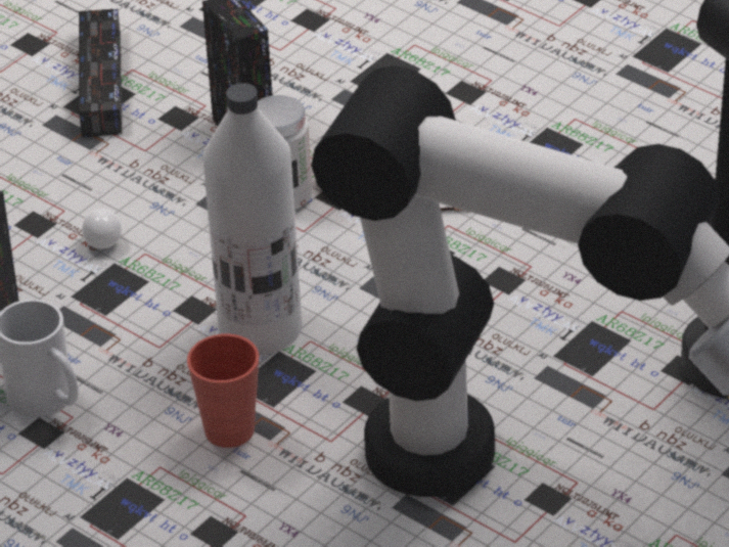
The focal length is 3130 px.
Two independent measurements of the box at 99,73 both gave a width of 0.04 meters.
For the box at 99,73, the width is 0.04 meters.
